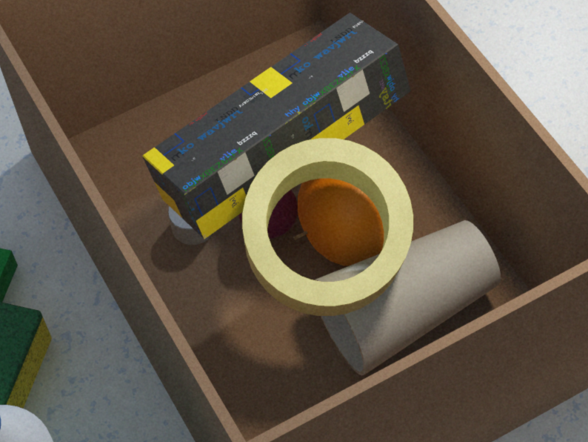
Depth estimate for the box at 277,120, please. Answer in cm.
90.9 cm
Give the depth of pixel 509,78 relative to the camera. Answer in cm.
111.1 cm
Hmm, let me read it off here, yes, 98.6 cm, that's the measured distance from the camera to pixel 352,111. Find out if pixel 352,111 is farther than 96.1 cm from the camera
yes
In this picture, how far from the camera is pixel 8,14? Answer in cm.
102.5 cm
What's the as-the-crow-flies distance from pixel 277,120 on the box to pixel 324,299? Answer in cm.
12.5 cm
